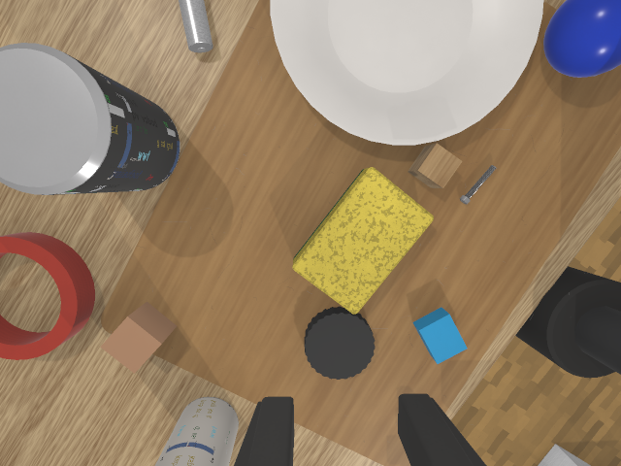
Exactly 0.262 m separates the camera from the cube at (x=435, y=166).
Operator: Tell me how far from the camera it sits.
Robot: It's 0.262 m away.
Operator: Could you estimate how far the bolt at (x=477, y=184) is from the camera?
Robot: The camera is 0.285 m from the bolt at (x=477, y=184).
